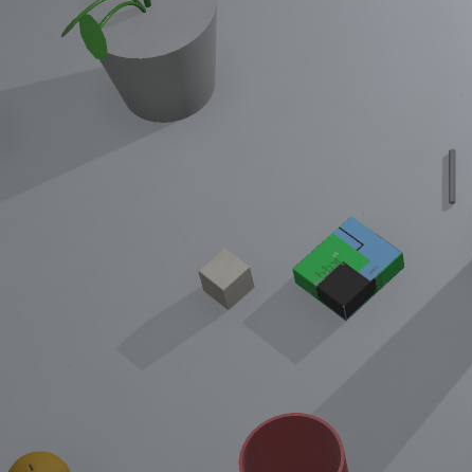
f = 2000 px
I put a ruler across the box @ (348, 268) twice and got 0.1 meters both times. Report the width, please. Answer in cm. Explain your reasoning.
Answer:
Physical span ≈ 10.0 cm (given)
No estimate is needed, so the answer is 10.0 cm.
